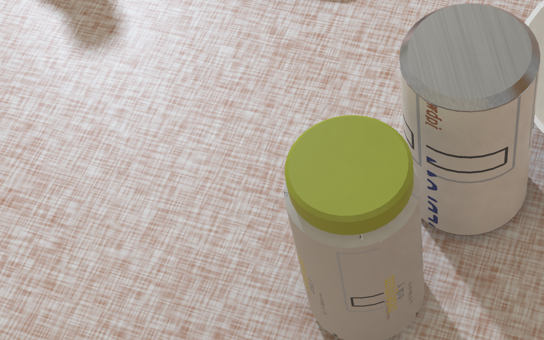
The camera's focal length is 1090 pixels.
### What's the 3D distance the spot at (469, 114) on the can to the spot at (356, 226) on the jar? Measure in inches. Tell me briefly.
They're about 3.1 inches apart.

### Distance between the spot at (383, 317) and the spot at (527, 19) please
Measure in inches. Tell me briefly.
I get 7.8 inches.

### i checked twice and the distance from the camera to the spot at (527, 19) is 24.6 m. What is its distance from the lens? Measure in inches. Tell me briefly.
That 24.6 m doesn't fit this picture. I'd estimate 24.6 inches.

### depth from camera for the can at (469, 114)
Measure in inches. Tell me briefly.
The depth is 19.9 inches.

